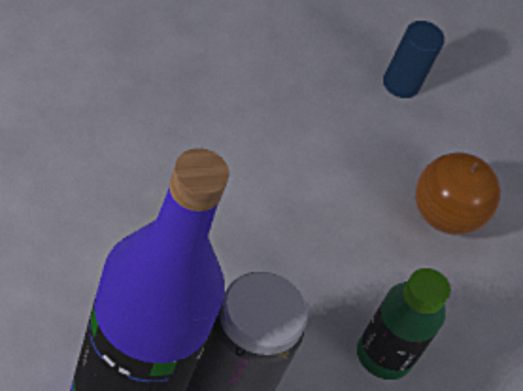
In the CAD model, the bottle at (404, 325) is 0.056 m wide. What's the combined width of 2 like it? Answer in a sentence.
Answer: It works out to 0.112 m.
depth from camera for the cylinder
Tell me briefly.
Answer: 1.502 m.
